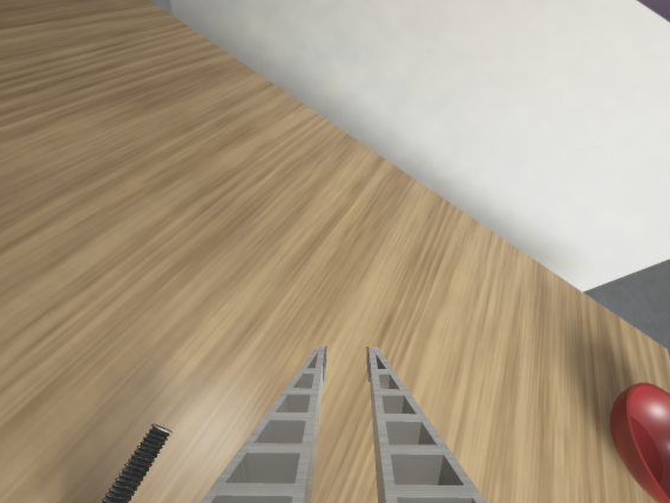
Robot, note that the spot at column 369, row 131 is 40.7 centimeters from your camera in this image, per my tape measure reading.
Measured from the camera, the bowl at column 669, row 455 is 20.2 centimeters away.
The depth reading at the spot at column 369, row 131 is 40.7 centimeters.
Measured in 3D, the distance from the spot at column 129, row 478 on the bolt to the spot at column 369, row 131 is 41 centimeters.
